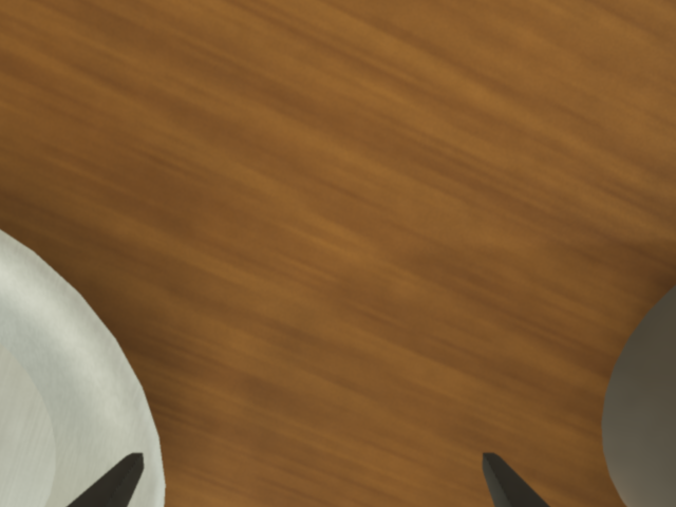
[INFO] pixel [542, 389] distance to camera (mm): 182
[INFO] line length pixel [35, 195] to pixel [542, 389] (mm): 152
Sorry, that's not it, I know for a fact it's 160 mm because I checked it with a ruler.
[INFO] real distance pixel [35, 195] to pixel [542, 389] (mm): 160
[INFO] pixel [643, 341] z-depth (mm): 181
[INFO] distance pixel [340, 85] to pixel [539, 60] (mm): 54
